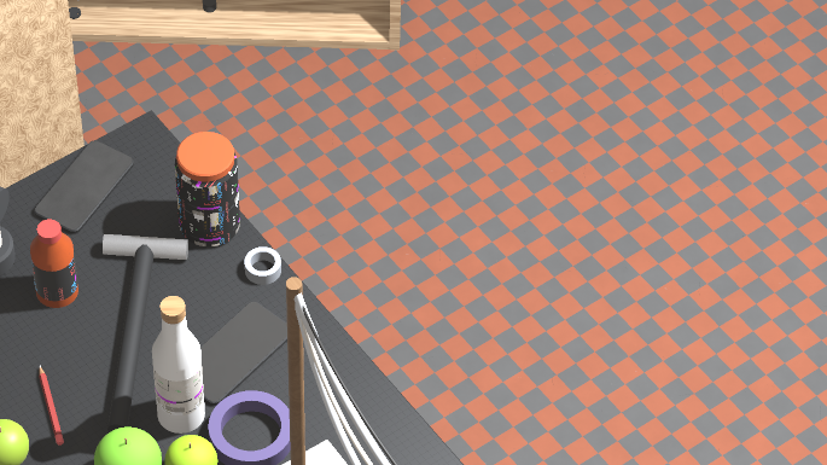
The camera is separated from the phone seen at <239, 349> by 3.77 m.
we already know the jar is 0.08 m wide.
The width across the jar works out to 0.08 m.
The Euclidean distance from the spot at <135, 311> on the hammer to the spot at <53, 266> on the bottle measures 0.12 m.
